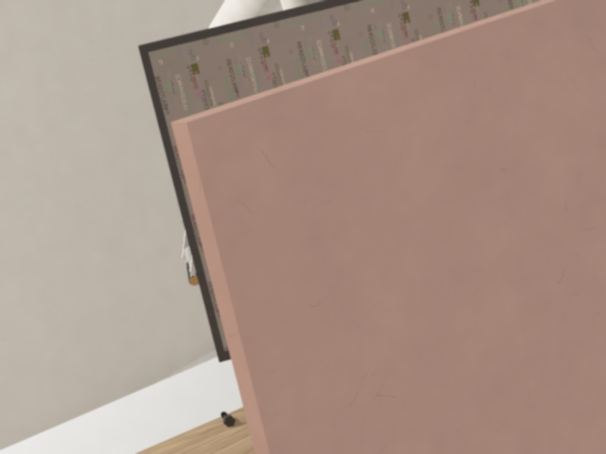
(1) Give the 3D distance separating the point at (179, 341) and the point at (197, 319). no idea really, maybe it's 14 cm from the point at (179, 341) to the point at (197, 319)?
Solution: About 10.1 cm.
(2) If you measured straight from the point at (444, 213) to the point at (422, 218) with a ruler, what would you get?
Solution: About 2 cm.
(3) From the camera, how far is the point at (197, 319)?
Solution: About 473 cm.
